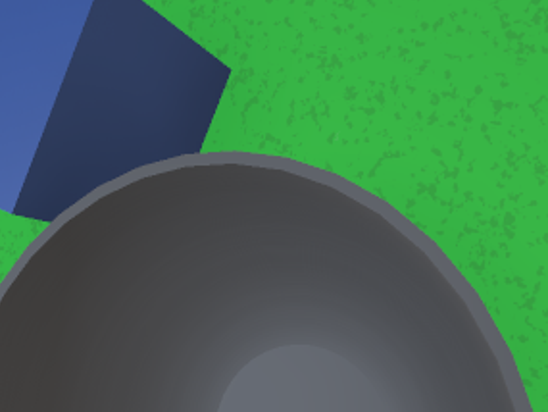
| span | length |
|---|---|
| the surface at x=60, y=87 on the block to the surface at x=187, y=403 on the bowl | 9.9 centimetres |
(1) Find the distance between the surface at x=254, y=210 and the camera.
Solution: 16.6 centimetres
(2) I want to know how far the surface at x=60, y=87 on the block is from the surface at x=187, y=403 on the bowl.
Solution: 9.9 centimetres
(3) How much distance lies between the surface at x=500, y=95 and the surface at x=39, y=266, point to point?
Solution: 13.3 centimetres
